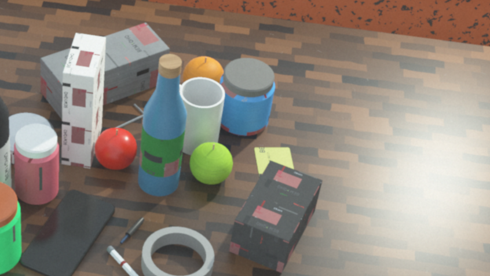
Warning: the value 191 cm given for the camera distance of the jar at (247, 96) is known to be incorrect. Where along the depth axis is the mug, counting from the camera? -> 165 cm from the camera.
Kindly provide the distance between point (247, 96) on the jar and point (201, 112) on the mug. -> Estimated: 8 cm.
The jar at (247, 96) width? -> I'd put it at 7 cm.
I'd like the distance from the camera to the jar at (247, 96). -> That's 169 cm.
